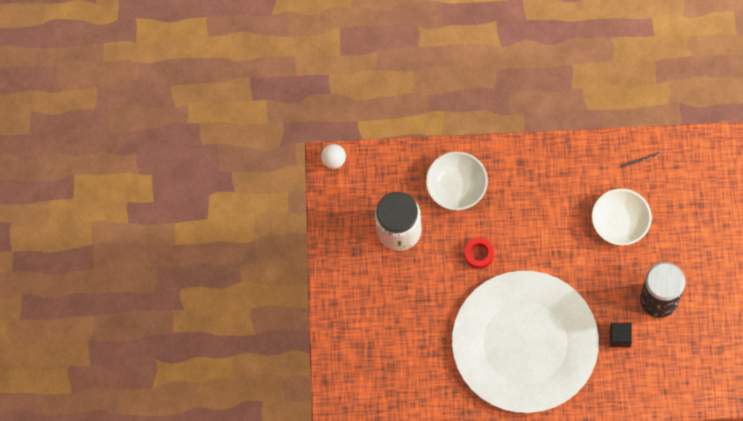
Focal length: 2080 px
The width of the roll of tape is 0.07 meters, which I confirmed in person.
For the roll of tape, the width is 0.07 meters.
